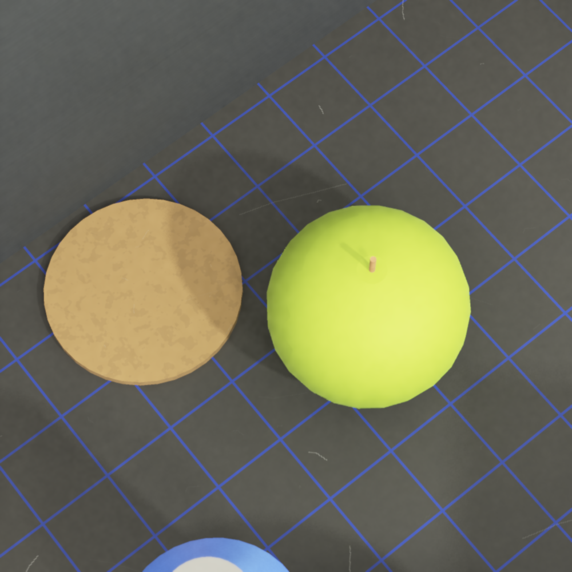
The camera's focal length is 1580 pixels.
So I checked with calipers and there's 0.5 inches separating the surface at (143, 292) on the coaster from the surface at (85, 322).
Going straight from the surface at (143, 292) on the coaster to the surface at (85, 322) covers 0.5 inches.
